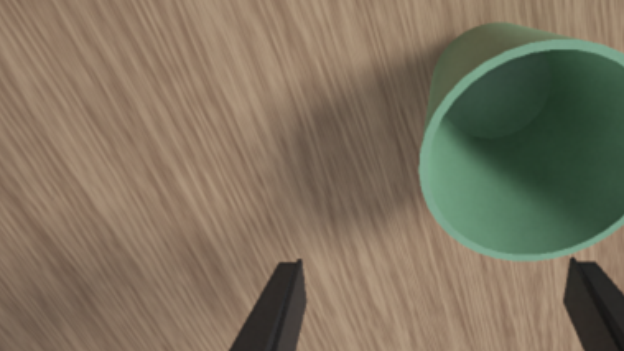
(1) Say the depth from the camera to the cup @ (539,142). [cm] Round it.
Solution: 22
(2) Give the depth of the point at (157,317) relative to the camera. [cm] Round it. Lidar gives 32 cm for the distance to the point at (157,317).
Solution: 32
